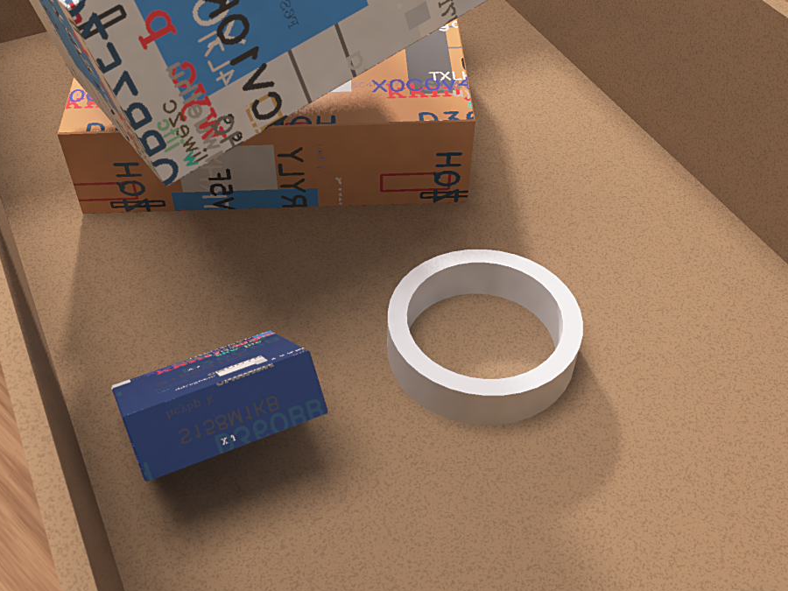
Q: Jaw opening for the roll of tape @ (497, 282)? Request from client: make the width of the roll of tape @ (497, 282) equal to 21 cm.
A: About 9.3 cm.
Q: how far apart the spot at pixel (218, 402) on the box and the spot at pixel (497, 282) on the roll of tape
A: About 18 cm.
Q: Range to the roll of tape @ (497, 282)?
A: About 49 cm.
